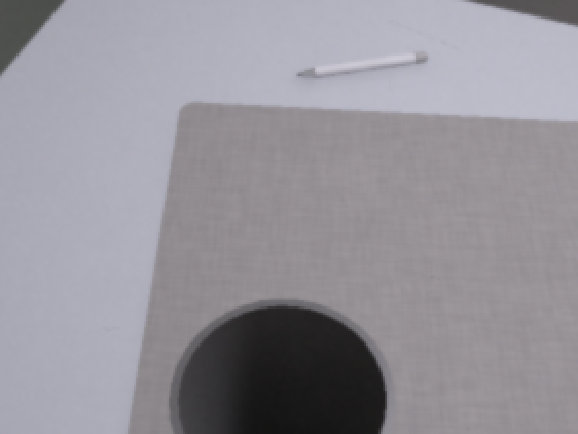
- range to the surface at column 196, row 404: 26.8 cm
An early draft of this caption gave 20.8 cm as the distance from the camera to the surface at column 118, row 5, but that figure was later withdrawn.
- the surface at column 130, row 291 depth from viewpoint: 40.6 cm
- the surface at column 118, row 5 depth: 56.8 cm
